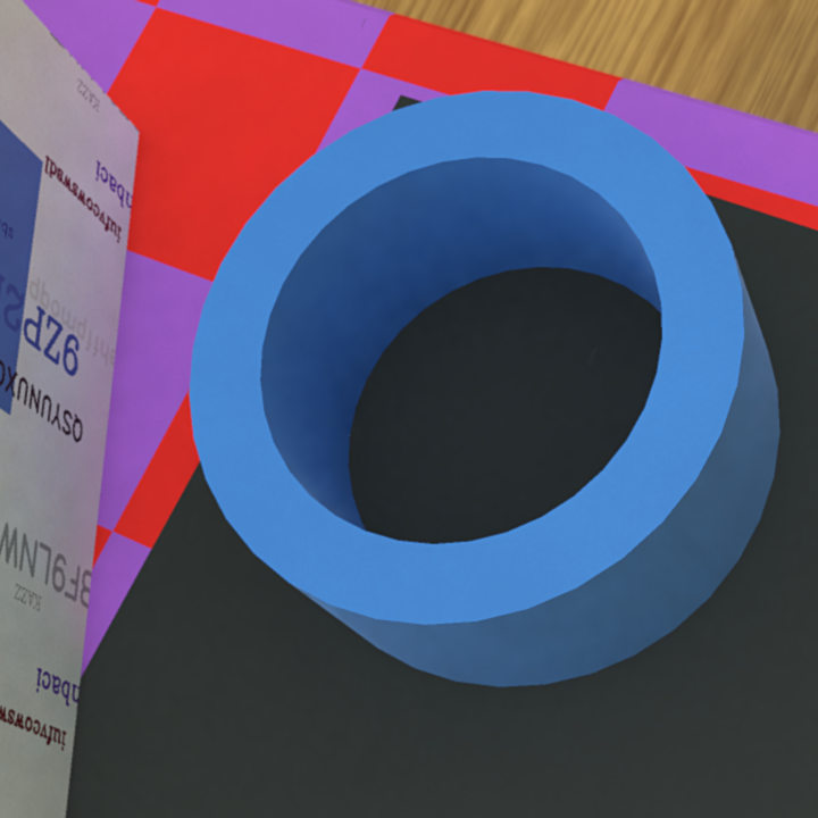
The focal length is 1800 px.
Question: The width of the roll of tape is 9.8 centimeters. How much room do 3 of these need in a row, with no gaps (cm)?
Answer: 29.4 centimeters

